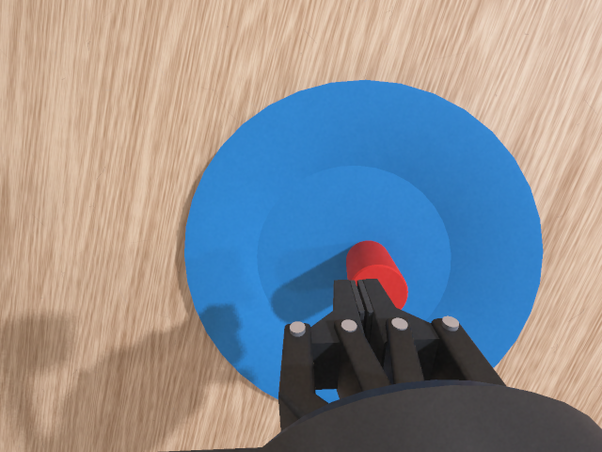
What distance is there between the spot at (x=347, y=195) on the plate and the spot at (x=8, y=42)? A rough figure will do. 26 cm.
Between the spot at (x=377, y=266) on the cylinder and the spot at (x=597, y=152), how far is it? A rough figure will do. 16 cm.
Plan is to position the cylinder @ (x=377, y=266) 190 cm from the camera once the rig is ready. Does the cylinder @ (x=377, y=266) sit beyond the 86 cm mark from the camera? Nope.
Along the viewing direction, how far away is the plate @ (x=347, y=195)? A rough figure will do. 20 cm.
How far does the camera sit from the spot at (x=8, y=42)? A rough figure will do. 22 cm.
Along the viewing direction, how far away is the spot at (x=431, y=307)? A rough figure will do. 21 cm.
